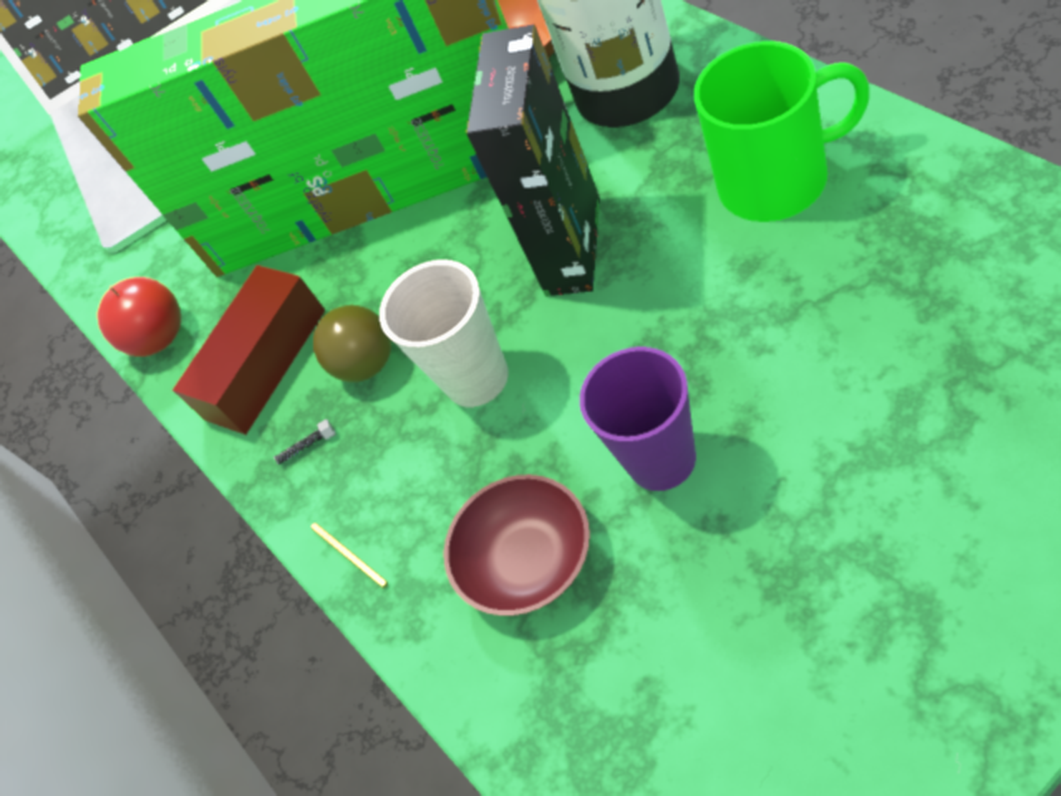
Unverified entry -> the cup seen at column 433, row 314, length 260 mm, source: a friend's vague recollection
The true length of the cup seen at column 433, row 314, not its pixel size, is 103 mm.
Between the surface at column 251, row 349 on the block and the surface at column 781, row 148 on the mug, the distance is 403 mm.
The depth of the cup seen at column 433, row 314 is 783 mm.
